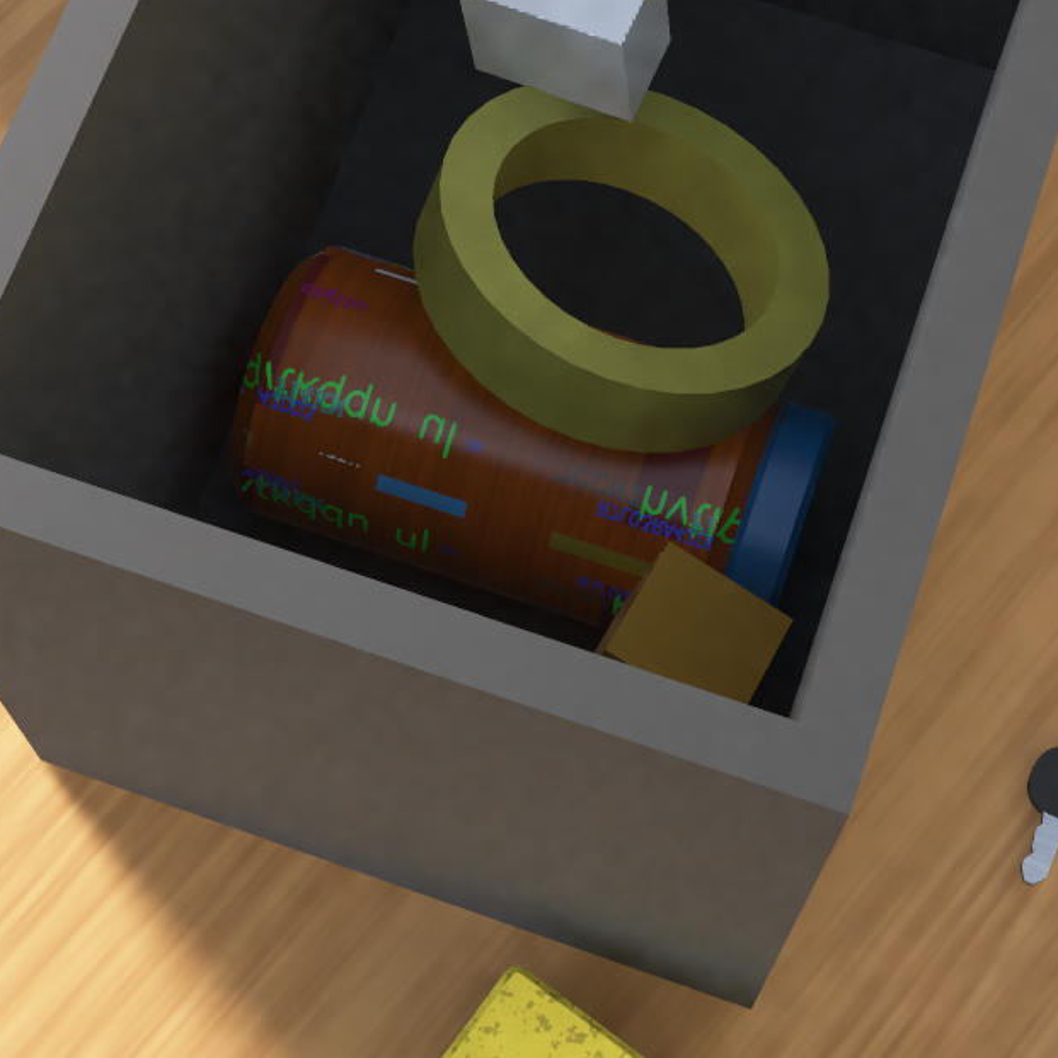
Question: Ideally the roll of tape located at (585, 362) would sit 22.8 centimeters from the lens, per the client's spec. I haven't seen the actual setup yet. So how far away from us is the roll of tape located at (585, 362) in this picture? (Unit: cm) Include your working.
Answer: Real size ~ 10.0 cm
Endpoints: (436, 175), (799, 357)
Size in pixels = sqrt((799 - 436)**2 + (357 - 175)**2) = 406 px
Focal length ~ 2610 px
Depth = focal length * real size / size in pixels = 2610 * 10.0 / 406 = 64.3 cm
